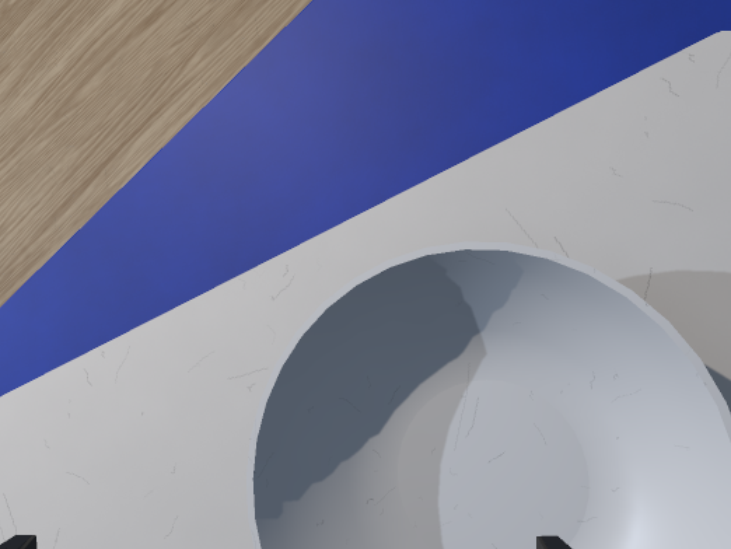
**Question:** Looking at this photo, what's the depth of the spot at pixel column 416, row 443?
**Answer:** 31 centimeters

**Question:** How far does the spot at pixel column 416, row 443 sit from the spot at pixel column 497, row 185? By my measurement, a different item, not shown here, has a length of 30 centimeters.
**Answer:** 11.6 centimeters

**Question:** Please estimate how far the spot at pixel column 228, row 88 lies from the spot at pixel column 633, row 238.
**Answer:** 20.9 centimeters

